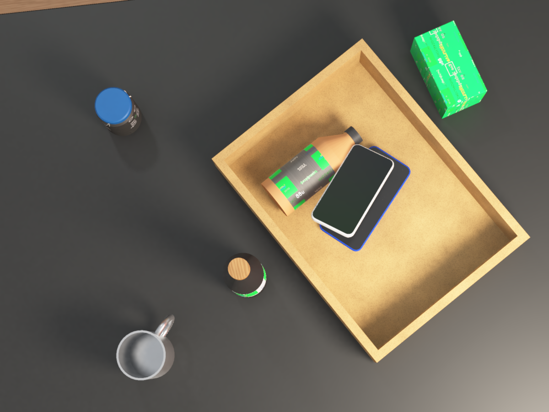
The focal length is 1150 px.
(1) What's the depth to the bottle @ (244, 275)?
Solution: Around 160 centimeters
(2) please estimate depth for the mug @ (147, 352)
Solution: Around 182 centimeters
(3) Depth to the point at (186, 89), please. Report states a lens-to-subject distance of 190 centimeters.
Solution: 190 centimeters
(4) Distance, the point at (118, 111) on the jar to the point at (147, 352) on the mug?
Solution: Around 39 centimeters
